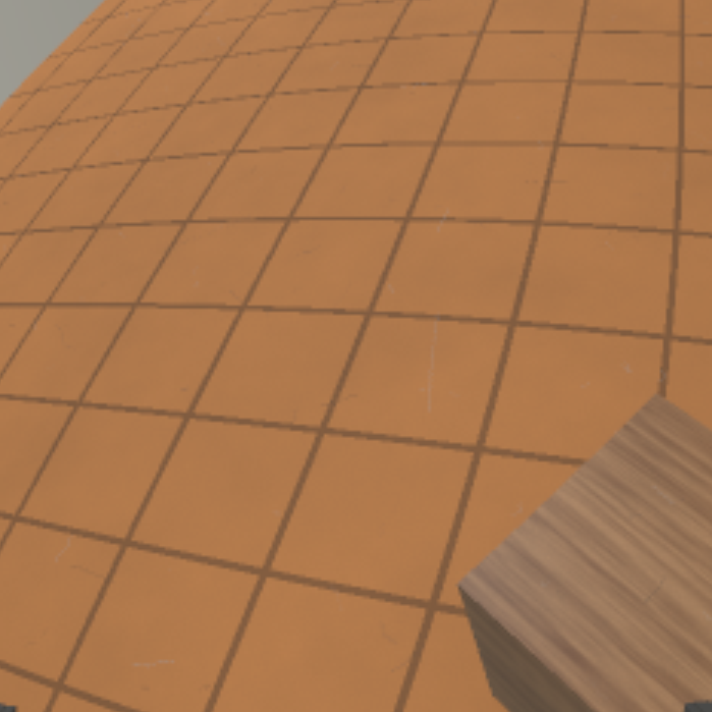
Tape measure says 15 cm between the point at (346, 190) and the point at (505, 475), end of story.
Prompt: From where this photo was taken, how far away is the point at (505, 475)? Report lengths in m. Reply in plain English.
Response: Seen from the camera, the point at (505, 475) lies at a depth of 0.222 m.

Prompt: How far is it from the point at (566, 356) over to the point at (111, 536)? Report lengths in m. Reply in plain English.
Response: A straight line from the point at (566, 356) to the point at (111, 536) would be 0.149 m long.

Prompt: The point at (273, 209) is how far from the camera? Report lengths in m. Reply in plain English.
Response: Seen from the camera, the point at (273, 209) lies at a depth of 0.332 m.

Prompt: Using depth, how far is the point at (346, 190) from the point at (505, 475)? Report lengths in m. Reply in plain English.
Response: Taking depth into account, the point at (346, 190) and the point at (505, 475) are 0.15 m apart.

